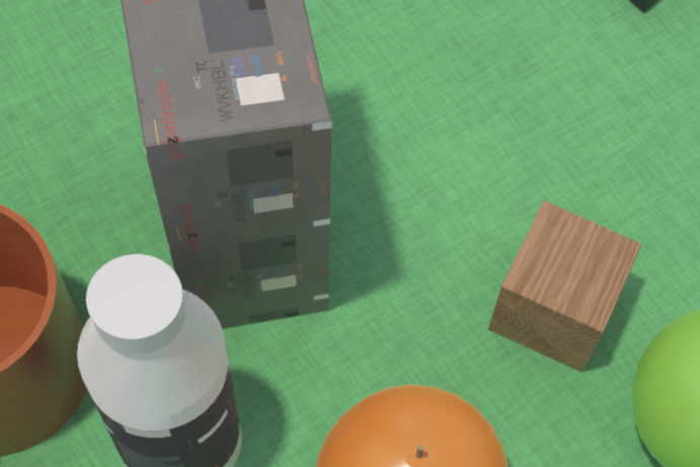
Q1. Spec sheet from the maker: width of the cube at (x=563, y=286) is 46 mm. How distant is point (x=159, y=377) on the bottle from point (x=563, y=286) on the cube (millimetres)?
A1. I get 181 mm.

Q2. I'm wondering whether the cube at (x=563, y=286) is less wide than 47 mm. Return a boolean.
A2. True

